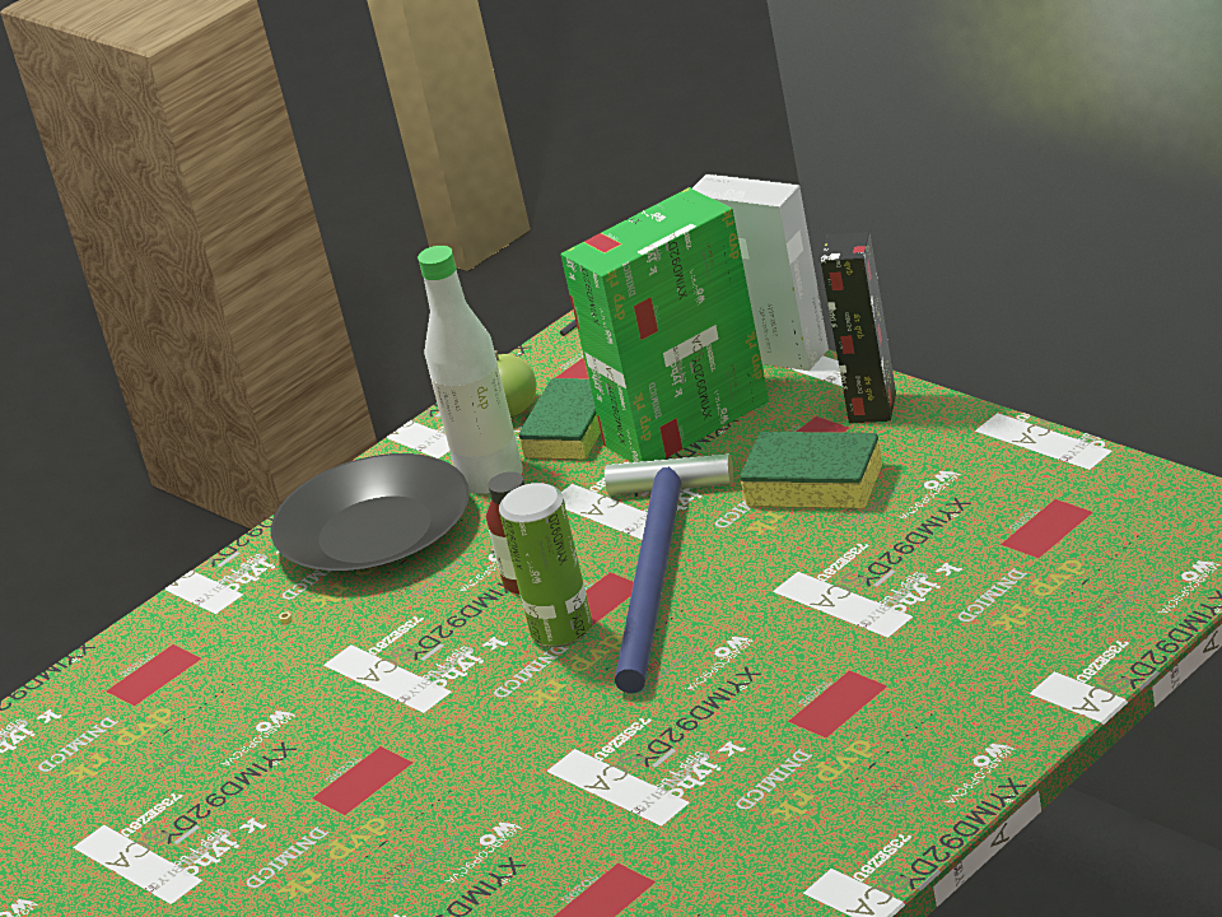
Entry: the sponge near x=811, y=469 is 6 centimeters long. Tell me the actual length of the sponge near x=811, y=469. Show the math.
Real span = 6.0 cm (from the question)
So the length is 6.0 cm.
